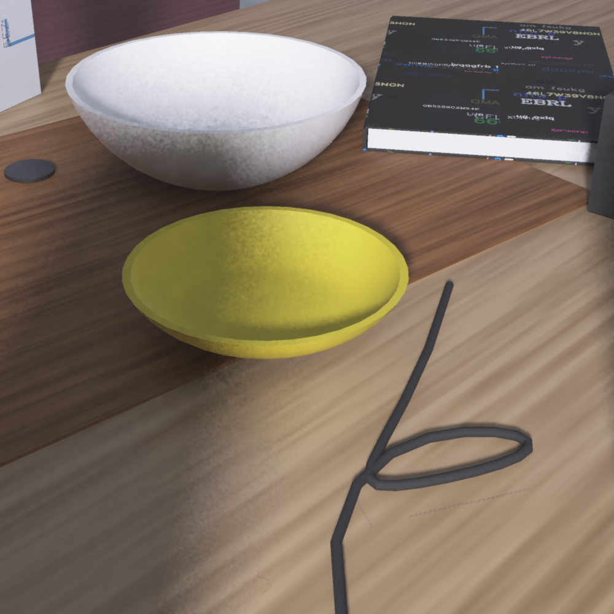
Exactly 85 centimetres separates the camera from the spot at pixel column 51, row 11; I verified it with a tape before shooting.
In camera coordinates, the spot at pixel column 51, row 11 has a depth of 85 centimetres.
